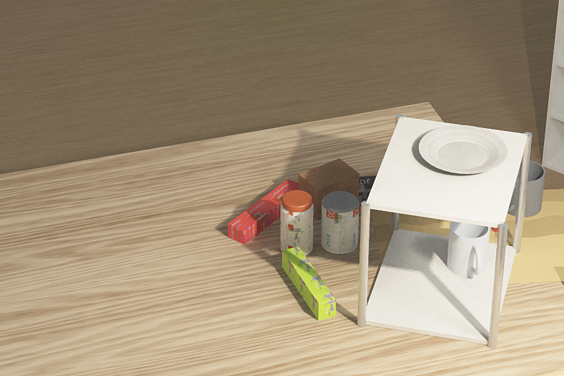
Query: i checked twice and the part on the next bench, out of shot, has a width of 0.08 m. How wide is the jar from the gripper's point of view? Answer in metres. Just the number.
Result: 0.06
